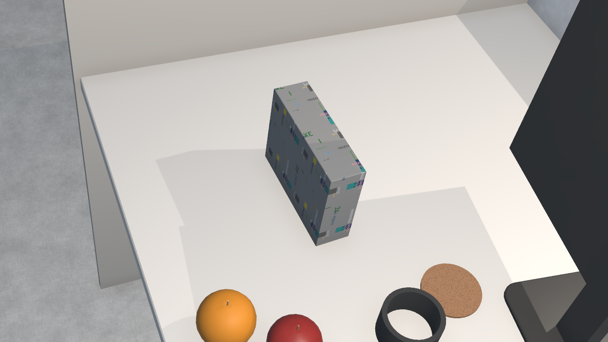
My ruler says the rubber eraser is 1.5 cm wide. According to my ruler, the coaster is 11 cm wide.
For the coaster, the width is 11 cm.
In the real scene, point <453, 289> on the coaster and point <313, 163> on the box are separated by 34.4 cm, point to point.
